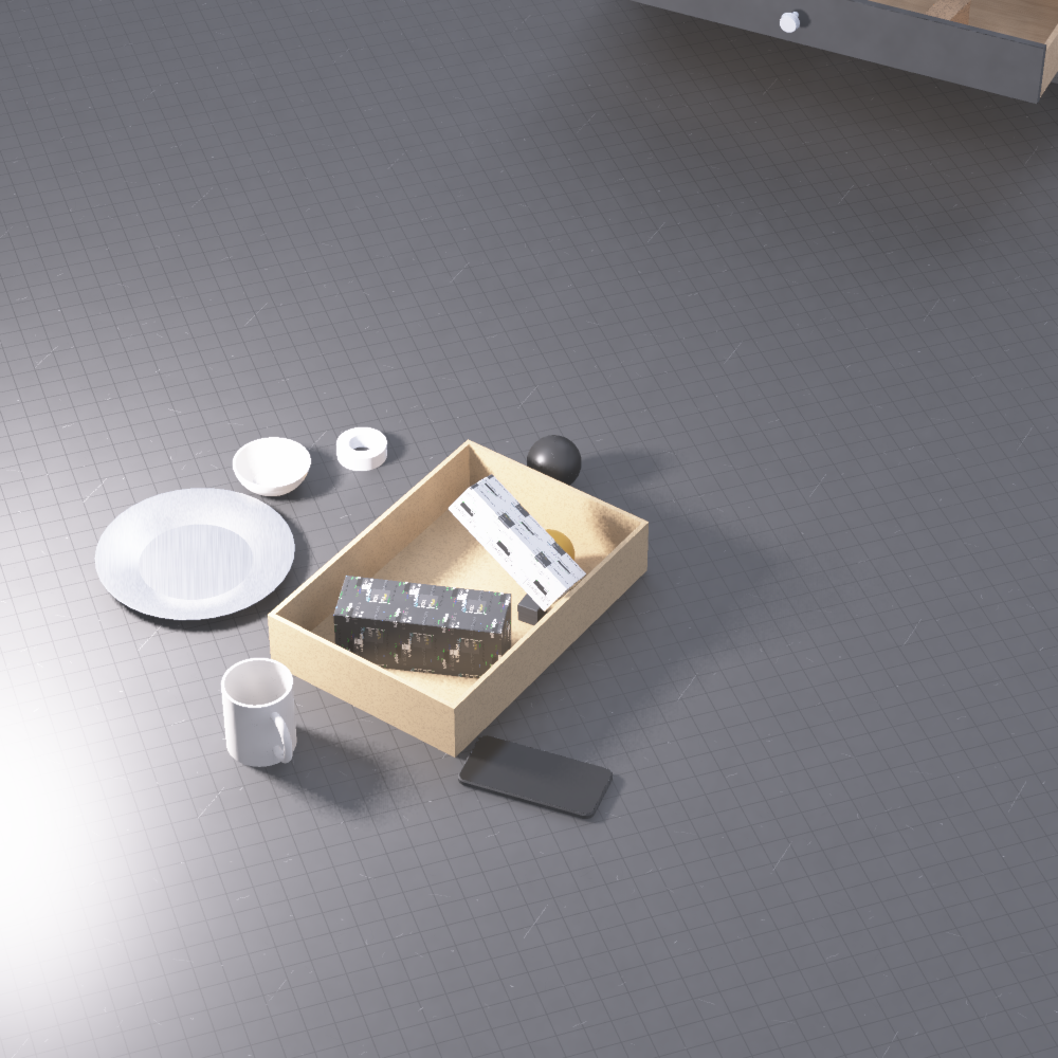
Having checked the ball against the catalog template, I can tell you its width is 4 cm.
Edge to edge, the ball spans 4 cm.
